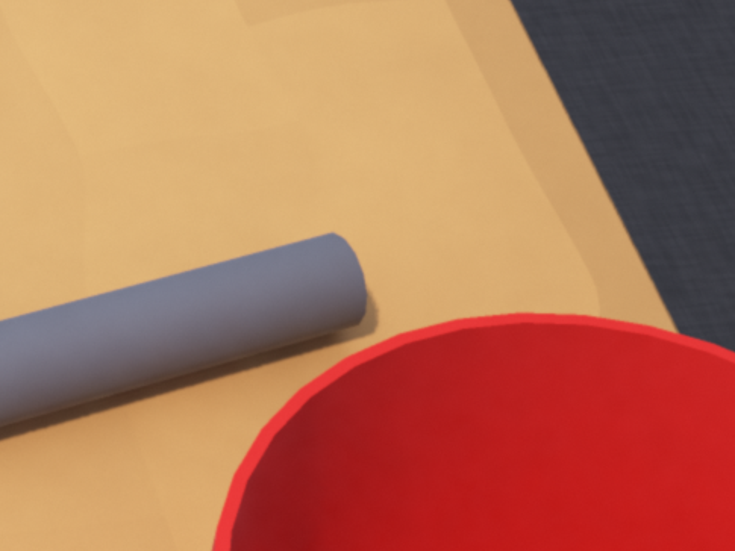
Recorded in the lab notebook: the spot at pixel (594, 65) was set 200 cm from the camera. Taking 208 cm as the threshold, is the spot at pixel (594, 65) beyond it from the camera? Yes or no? no
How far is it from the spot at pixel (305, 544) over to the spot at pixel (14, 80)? 18.3 cm
